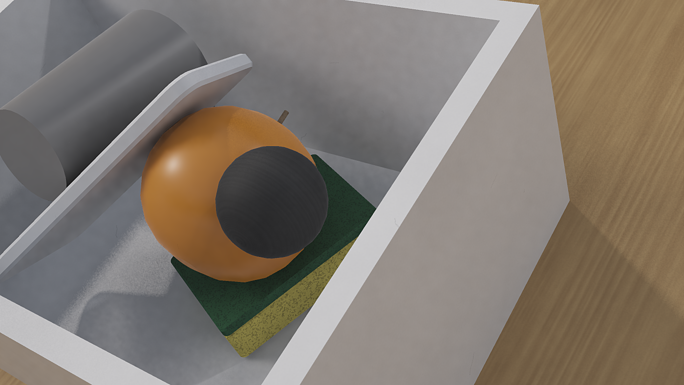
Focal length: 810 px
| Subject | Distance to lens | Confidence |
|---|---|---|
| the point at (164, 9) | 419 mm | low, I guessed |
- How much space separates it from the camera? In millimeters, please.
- Approximately 437 mm
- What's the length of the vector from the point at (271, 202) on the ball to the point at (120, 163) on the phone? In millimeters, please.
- Approximately 95 mm
